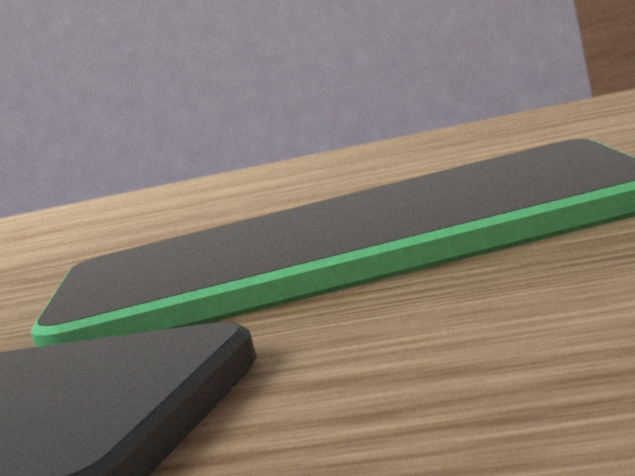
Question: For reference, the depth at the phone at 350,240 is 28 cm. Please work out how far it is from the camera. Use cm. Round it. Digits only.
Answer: 28

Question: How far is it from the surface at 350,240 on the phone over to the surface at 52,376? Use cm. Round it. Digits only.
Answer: 8

